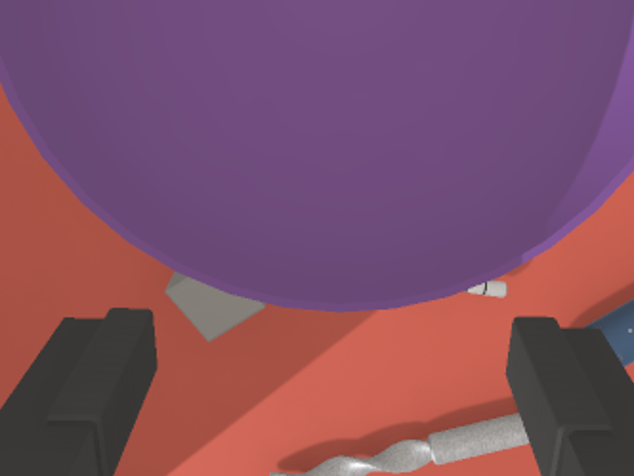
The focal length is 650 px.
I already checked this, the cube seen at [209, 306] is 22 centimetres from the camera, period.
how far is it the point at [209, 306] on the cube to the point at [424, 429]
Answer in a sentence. As the crow flies, the point at [209, 306] on the cube to the point at [424, 429] is 10.8 centimetres.
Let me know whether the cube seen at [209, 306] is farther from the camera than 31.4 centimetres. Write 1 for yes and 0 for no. 0
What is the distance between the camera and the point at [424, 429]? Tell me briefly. The camera depth at the point at [424, 429] is 27 centimetres.
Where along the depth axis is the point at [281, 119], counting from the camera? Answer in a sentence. Measured from the camera, the point at [281, 119] is 20.7 centimetres away.
